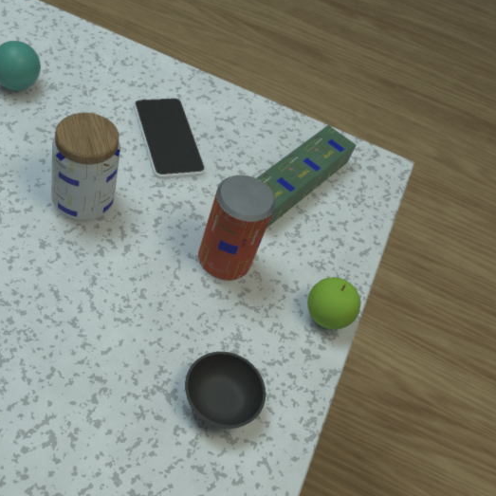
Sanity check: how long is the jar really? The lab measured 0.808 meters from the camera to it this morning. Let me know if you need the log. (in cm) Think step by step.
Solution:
Distance = 80.8 cm (your figure)
Endpoints: (83, 219), (87, 113)
Size in pixels = √((87 - 83)² + (219 - 113)²) = 106 px
Focal length ≈ 690 px
Actual size = distance × size in pixels / focal length = 80.8 × 106 / 690 = 12.4 cm
